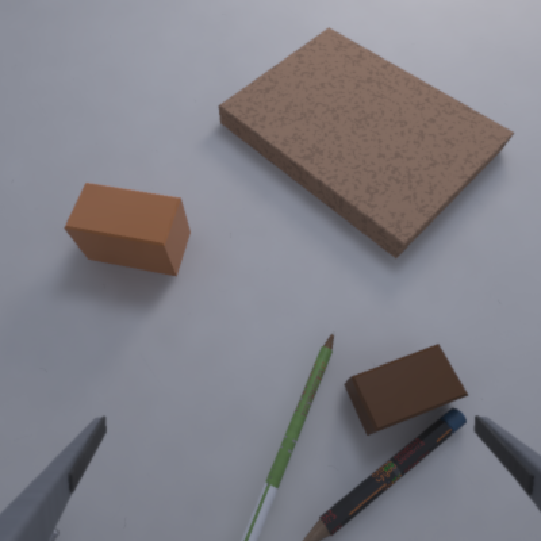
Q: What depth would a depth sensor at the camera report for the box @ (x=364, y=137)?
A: Roughly 30.5 cm from the viewpoint.
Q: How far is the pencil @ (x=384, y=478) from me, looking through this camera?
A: About 22.6 cm.
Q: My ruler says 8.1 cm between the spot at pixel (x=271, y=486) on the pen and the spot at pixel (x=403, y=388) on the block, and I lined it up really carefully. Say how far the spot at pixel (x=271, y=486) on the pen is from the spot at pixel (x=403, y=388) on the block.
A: No need to estimate: it's 8.1 cm.
